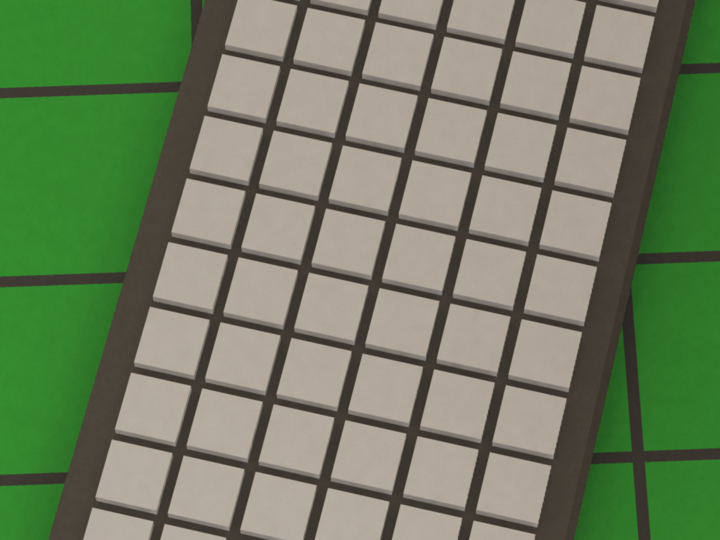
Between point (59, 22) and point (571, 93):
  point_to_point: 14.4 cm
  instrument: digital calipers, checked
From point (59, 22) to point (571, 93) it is 14.4 cm.
